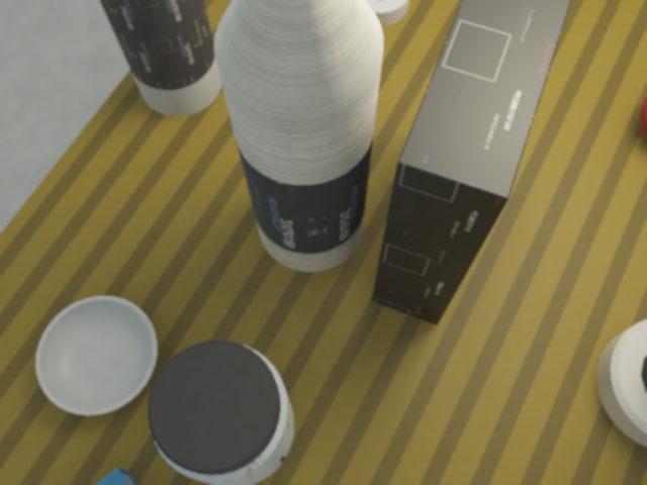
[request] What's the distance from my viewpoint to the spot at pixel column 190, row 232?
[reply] 56 centimetres
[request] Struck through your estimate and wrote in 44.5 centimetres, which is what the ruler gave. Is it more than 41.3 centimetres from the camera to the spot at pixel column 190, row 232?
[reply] yep
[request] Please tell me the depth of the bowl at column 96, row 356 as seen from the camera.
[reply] 41.1 centimetres
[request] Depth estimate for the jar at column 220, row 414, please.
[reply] 31.1 centimetres
